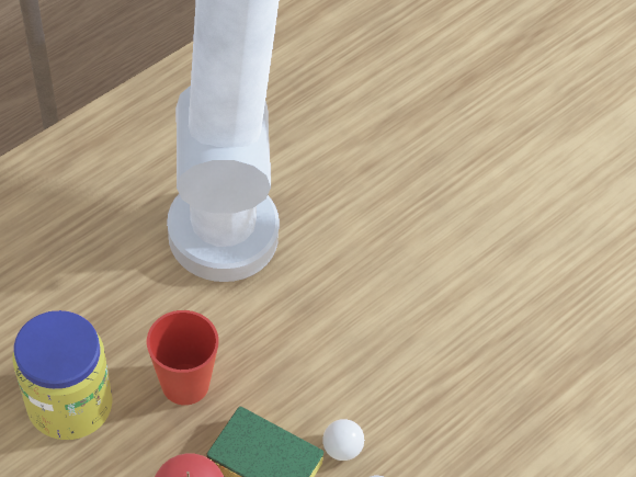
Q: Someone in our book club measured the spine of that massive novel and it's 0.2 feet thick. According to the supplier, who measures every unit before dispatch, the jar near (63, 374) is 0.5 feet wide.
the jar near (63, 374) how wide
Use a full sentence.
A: The span of the jar near (63, 374) from edge to edge is 0.5 feet.
